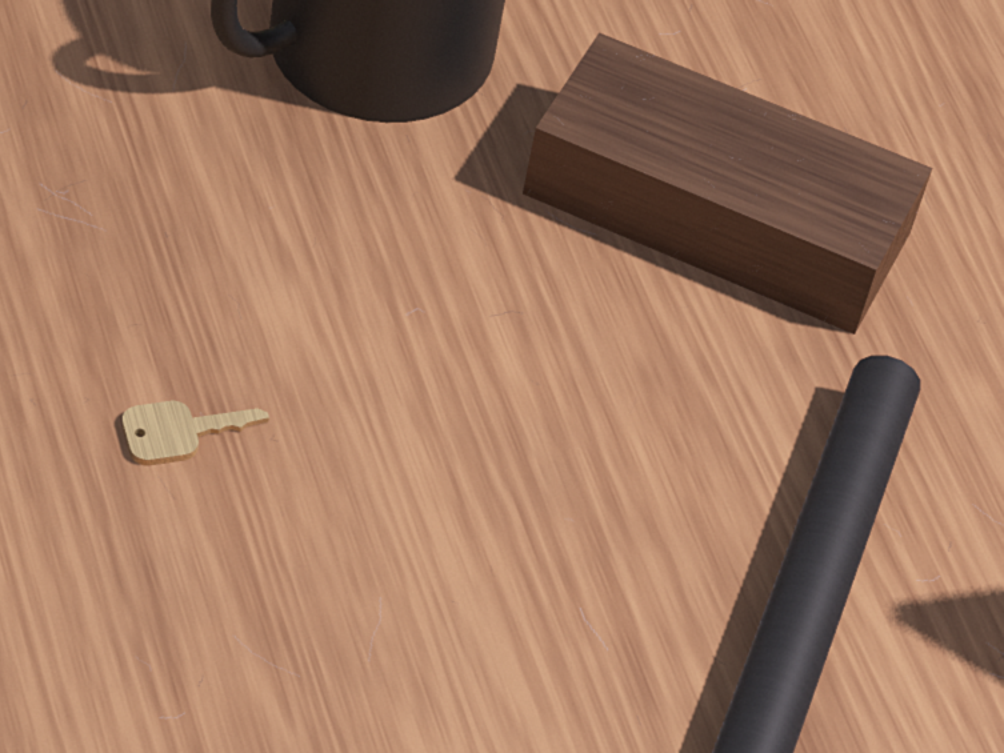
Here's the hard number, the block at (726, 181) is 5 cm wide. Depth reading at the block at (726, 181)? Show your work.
Real size = 5.0 cm (given)
Edge pixels: (688, 262), (757, 98)
Size in pixels = sqrt((757 - 688)**2 + (262 - 98)**2) = 178 px
Focal length ~ 3320 px
Distance from the camera = focal length * real size / size in pixels = 3320 * 5.0 / 178 = 93.3 cm
